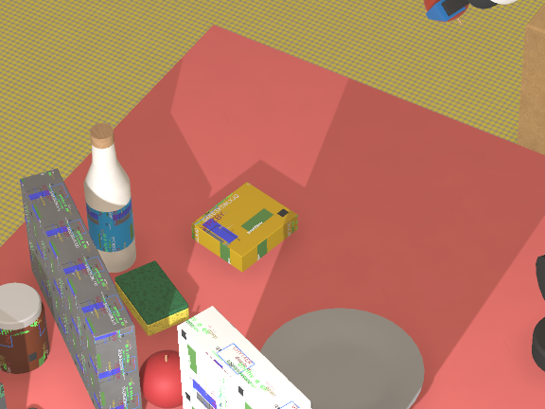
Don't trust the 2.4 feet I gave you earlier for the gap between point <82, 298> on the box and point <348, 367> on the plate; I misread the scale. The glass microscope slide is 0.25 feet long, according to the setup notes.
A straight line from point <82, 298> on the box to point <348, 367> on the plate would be 1.2 feet long.
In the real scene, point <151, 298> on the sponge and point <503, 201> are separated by 1.7 feet, point to point.
